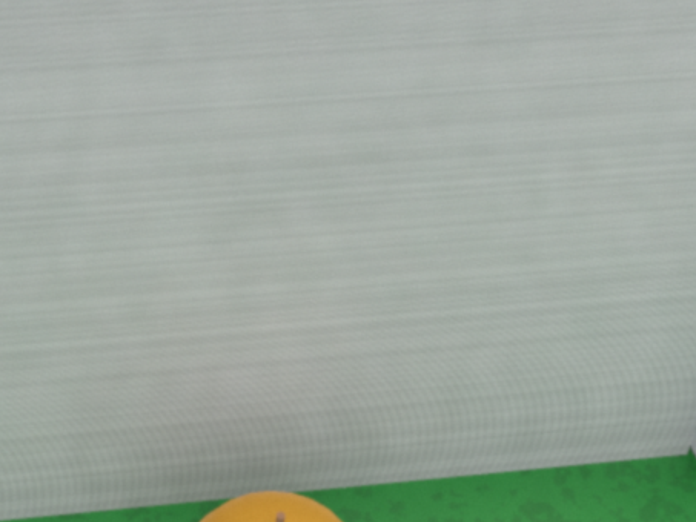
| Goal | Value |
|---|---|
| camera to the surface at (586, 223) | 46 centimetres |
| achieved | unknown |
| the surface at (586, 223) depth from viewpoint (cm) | 57.3 |
